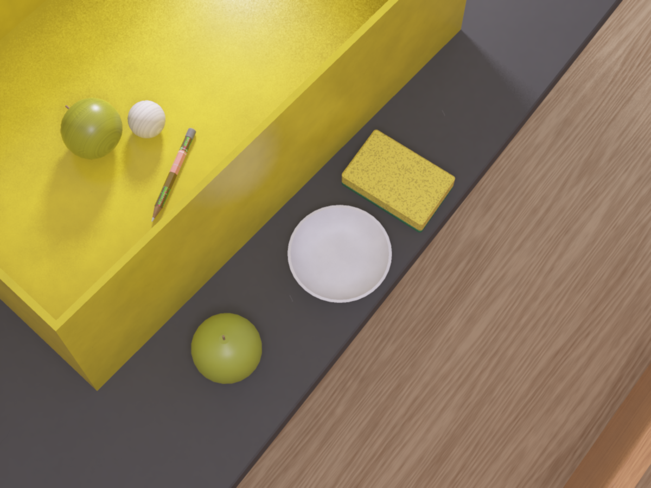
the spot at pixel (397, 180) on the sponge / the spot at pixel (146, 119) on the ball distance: 0.3 m.
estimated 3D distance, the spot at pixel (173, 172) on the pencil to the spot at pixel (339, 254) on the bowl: 0.2 m.
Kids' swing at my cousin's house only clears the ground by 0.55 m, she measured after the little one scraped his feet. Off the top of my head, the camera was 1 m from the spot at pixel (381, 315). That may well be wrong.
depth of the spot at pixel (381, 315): 2.2 m.
